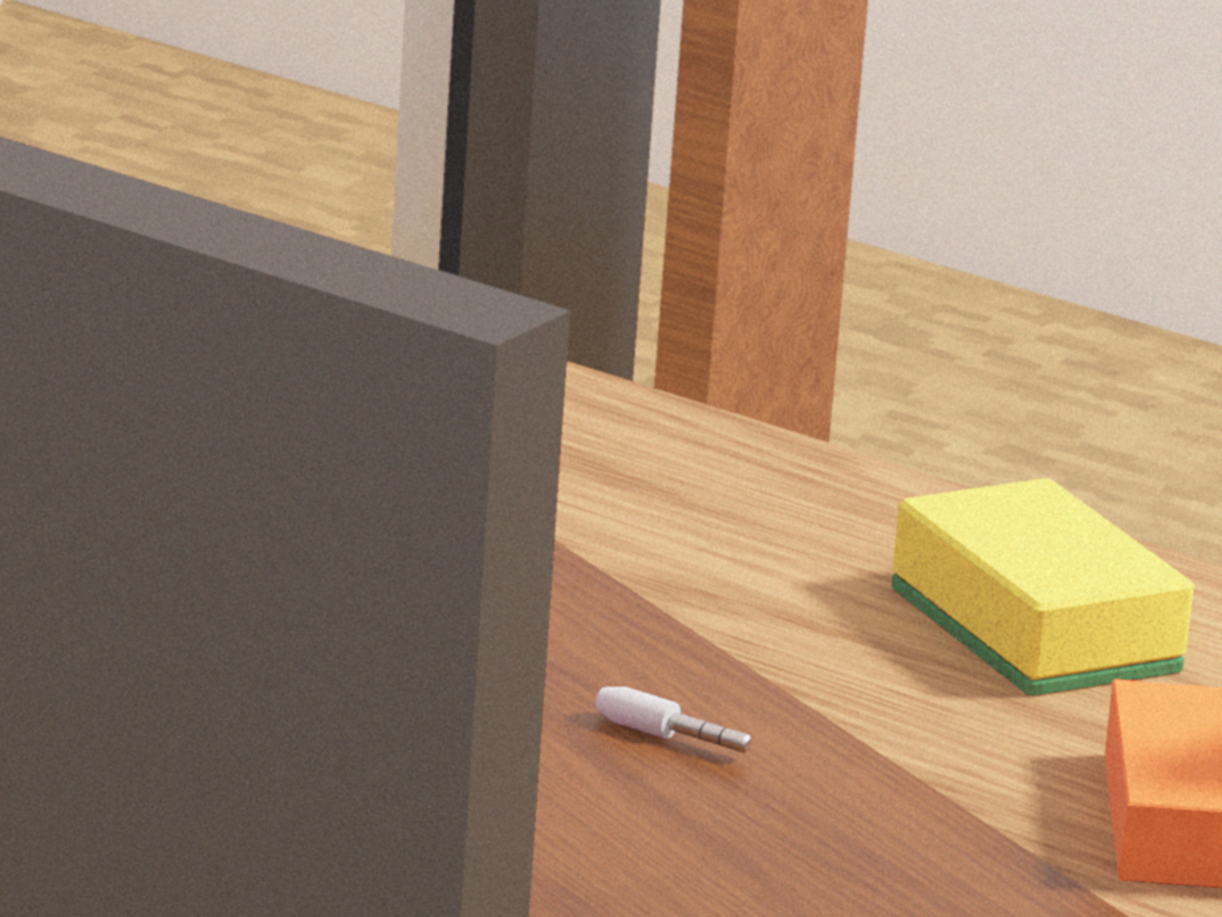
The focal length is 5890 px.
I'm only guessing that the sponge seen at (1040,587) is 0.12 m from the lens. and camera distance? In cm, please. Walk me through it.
True size ≈ 11.2 cm
Endpoints: (916, 498), (1161, 676)
Apparent size = √((1161 − 916)² + (676 − 498)²) = 303 px
Depth = focal length × true size ÷ apparent size = 5890 × 11.2 ÷ 303 = 217.7 cm
